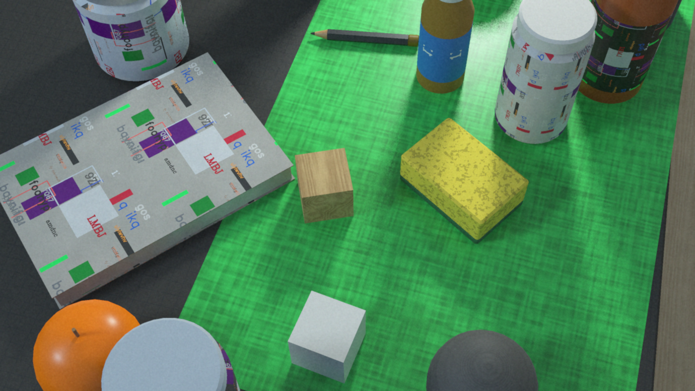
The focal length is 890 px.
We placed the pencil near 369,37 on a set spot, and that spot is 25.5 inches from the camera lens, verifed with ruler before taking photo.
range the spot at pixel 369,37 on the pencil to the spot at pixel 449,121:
4.2 inches.
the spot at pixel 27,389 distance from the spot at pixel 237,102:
8.9 inches.
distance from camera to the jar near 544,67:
21 inches.
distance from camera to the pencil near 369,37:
25.5 inches.
